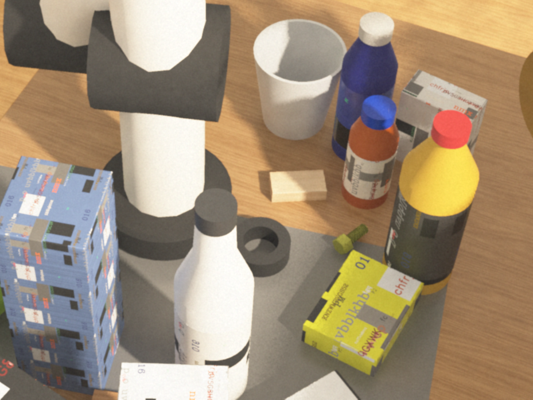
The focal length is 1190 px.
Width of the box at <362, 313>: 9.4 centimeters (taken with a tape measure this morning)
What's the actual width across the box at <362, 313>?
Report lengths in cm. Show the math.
Actual size ≈ 9.4 cm (from the question)
There's nothing to calculate: the width is 9.4 cm.
